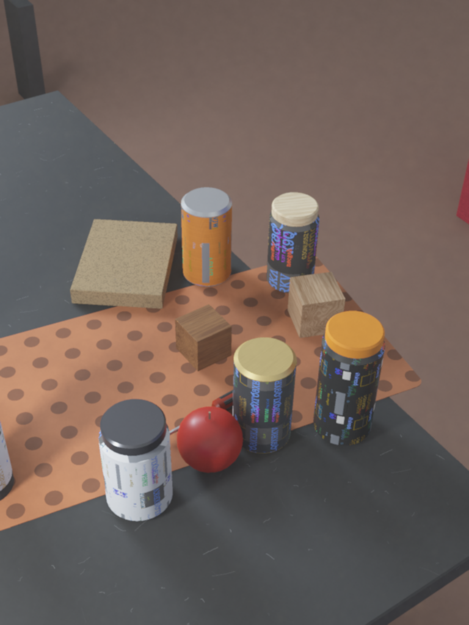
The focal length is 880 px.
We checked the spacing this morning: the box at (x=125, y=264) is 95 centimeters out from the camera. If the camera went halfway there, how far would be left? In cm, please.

47.5cm

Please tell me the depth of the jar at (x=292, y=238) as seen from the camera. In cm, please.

~89.4cm

